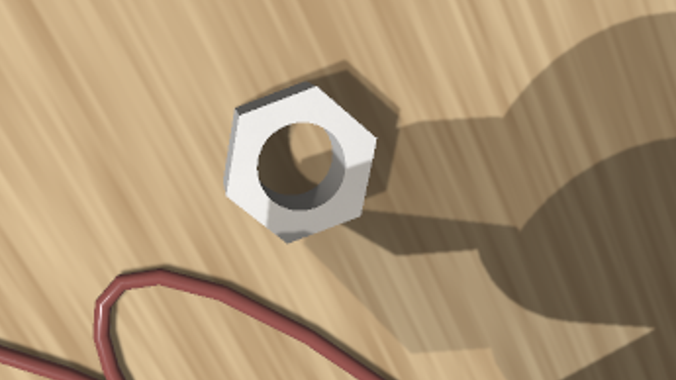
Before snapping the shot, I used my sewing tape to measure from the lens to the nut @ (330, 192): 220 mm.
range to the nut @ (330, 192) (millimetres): 220
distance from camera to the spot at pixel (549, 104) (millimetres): 243
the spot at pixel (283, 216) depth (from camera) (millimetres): 214
